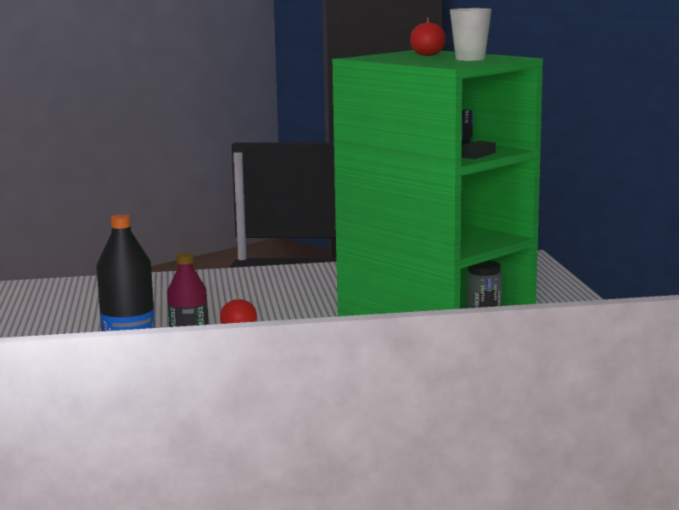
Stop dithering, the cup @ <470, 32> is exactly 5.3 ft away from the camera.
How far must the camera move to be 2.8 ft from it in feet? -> 2.5 ft.
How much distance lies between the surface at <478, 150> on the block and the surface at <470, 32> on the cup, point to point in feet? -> 0.5 ft.
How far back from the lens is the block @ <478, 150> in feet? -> 5.3 ft.
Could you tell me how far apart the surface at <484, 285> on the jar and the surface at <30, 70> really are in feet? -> 8.4 ft.
